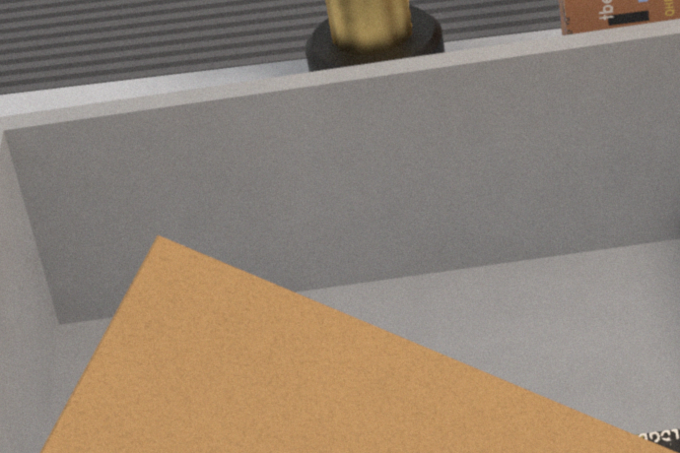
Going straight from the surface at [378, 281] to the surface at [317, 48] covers 18.2 centimeters.
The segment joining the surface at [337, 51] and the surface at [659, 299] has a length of 26 centimeters.
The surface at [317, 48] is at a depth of 112.4 centimeters.
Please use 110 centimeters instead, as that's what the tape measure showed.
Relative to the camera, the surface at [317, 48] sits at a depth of 110 centimeters.
